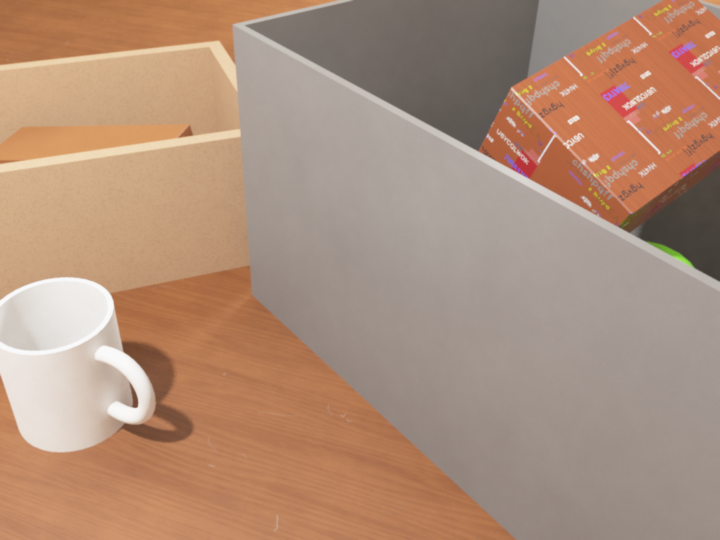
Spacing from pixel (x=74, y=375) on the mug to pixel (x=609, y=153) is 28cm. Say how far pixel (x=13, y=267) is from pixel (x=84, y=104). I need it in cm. 17.3cm
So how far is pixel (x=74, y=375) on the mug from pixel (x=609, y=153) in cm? 28cm
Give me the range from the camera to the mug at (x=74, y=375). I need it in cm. 40.1cm
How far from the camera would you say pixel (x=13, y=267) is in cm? 50.3cm
